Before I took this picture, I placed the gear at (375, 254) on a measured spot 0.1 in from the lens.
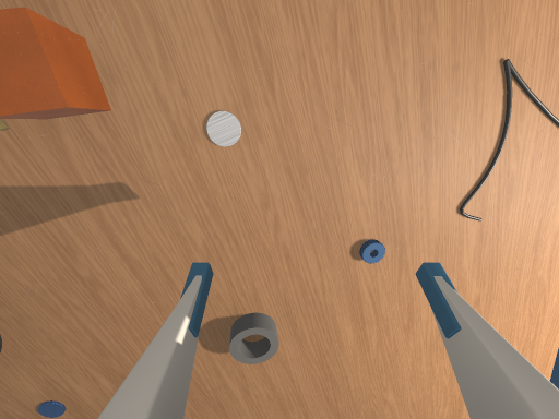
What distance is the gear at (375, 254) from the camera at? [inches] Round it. Roughly 9 in. The 0.1 in figure must have the wrong number or unit.
